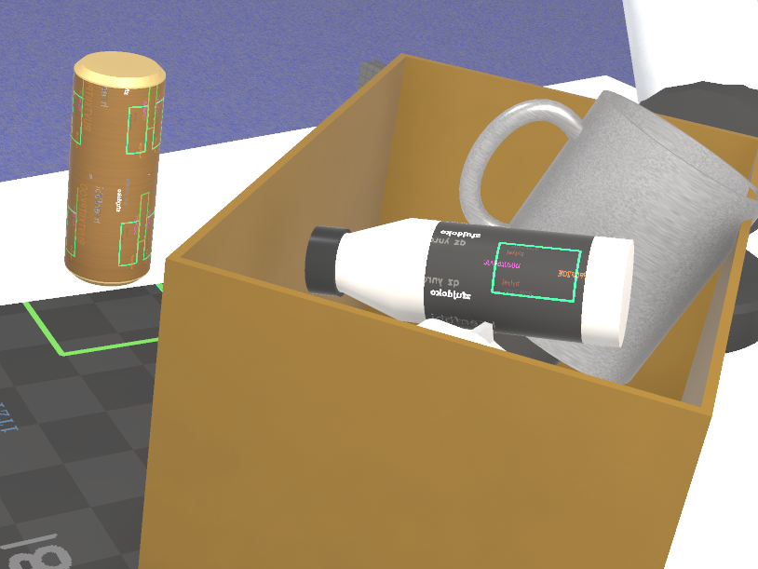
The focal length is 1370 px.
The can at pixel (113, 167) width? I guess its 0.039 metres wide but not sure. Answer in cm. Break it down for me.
Depth ≈ 81.1 cm
Endpoints: (69, 165), (158, 172)
Apparent span = √((158 - 69)² + (172 - 165)²) = 89 px
Actual span = depth · apparent span / focal length = 81.1 · 89 / 1370 = 5.3 cm
